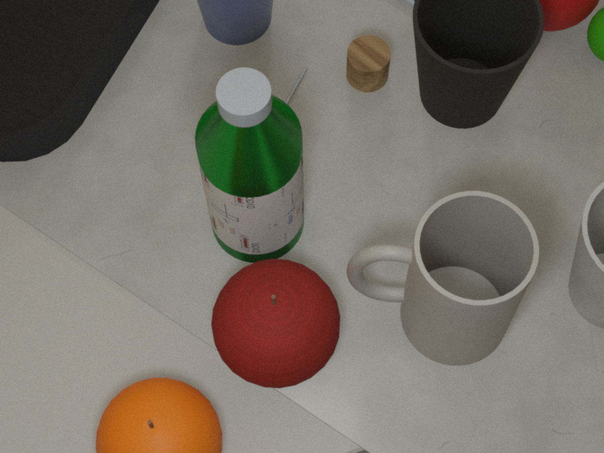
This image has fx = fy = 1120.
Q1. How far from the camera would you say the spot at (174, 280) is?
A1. 74.2 cm.

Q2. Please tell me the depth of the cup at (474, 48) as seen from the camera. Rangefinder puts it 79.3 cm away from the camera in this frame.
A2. 79.3 cm.

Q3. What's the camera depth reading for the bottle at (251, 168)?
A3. 63.2 cm.

